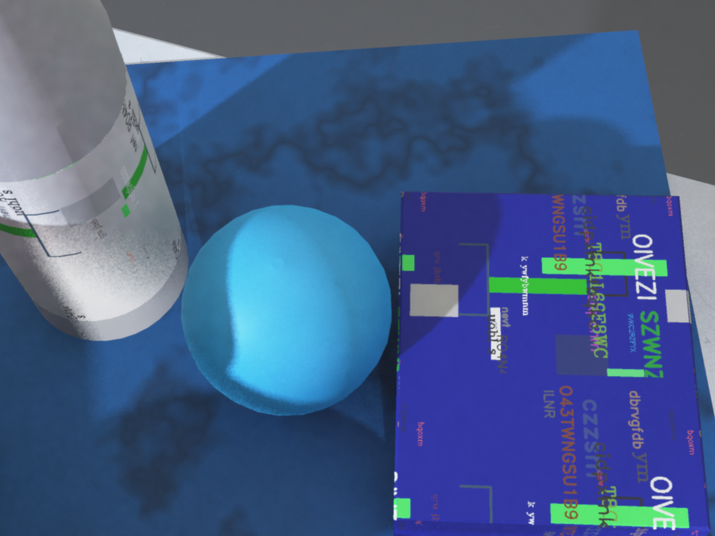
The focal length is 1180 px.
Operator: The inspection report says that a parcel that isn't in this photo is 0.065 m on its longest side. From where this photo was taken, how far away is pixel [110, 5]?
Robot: 1.449 m or so.
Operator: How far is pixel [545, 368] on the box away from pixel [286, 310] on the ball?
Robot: They're about 0.072 m apart.
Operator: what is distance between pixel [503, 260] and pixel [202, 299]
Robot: That's roughly 0.084 m.
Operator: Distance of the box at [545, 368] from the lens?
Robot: About 0.311 m from the camera.
